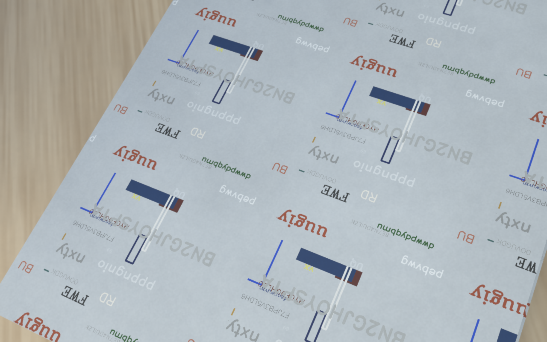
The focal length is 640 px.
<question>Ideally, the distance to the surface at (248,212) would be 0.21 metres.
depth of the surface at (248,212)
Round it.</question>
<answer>0.22 metres</answer>
